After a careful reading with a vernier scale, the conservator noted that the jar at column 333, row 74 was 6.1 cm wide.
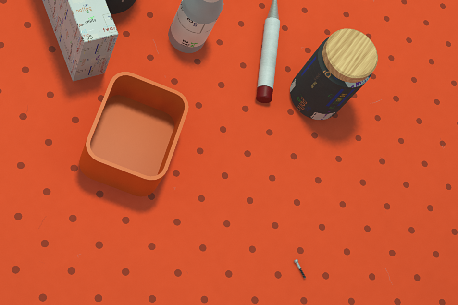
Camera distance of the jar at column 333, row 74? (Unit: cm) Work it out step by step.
Actual span ≈ 6.1 cm, as given
Edge pixels: (313, 54), (354, 93)
Apparent span = √((354 - 313)² + (93 - 54)²) = 57 px
Focal length ≈ 930 px
Depth = focal length × actual span / apparent span = 930 × 6.1 / 57 = 99.5 cm
